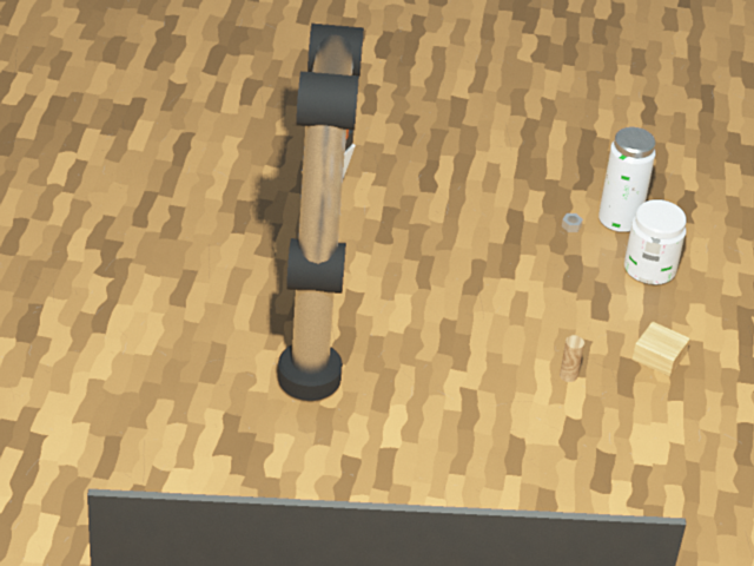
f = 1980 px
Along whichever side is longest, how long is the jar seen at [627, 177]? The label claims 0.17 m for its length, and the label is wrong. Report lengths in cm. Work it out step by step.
Distance from the camera ≈ 282.5 cm
Edges: (617, 230), (637, 127)
Size in the image = √((637 - 617)² + (230 - 127)²) = 105 px
True size = distance from the camera × size in the image / focal length = 282.5 × 105 / 1980 = 15.0 cm
